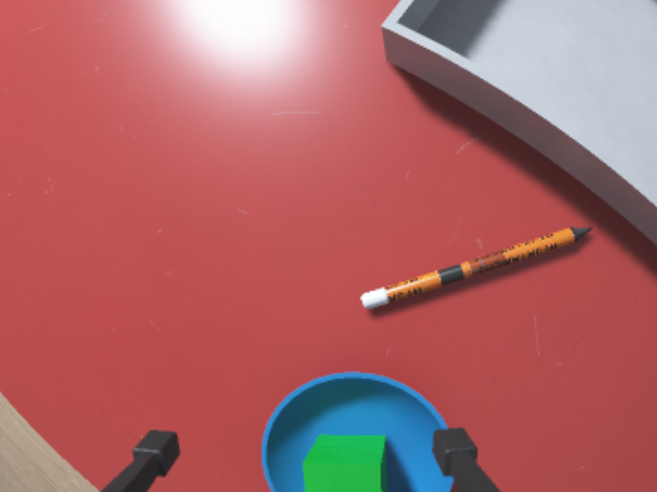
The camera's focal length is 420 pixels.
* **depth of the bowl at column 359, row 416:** 9 in
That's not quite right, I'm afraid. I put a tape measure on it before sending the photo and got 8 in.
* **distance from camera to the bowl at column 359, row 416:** 8 in
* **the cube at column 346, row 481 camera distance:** 7 in
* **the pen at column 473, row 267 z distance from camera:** 8 in
